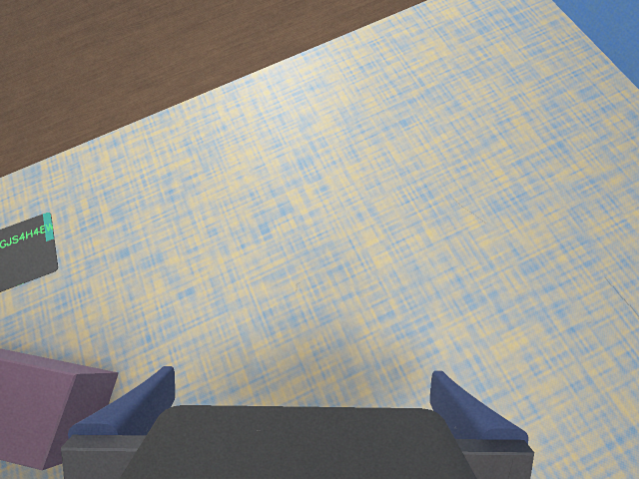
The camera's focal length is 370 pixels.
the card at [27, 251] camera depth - 291 mm
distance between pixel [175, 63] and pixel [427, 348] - 1264 mm
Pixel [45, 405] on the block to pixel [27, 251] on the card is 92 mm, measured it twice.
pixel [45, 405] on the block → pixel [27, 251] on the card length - 92 mm
